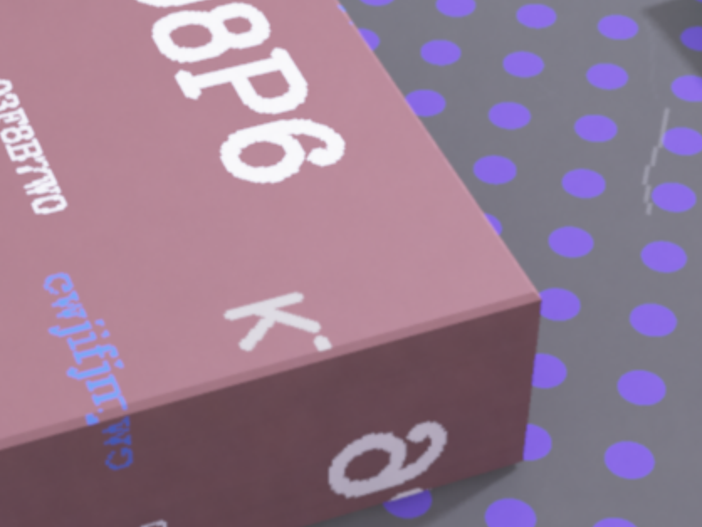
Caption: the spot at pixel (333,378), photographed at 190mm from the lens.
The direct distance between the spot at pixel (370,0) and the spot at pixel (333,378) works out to 92mm.
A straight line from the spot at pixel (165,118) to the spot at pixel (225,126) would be 6mm long.
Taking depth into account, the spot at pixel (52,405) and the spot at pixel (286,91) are 50mm apart.
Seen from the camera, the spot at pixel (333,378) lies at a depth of 190mm.
